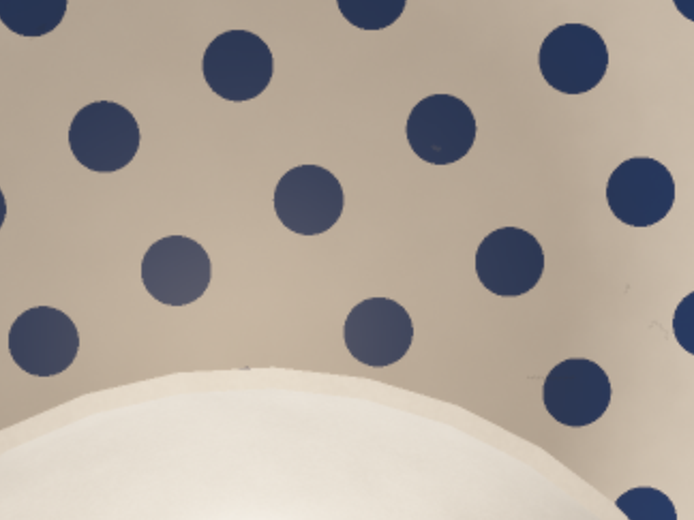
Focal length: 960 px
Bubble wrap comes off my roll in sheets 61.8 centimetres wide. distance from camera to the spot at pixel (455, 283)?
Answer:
Roughly 19.9 centimetres.
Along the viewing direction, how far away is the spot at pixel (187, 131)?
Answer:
Roughly 19.3 centimetres.
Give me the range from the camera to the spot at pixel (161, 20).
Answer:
Roughly 19.3 centimetres.
